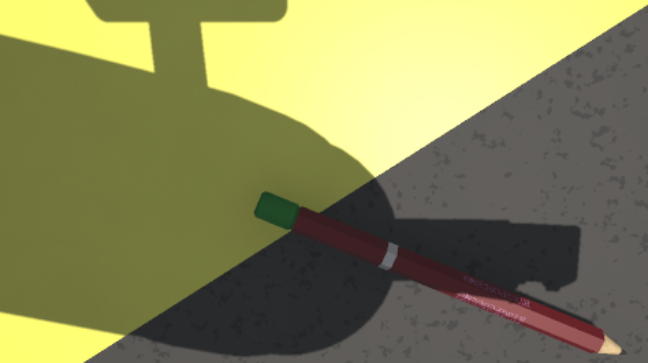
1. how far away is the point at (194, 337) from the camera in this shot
21 cm
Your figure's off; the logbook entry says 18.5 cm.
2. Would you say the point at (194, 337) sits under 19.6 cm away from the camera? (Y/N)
Y
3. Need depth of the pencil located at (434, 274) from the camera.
17.3 cm
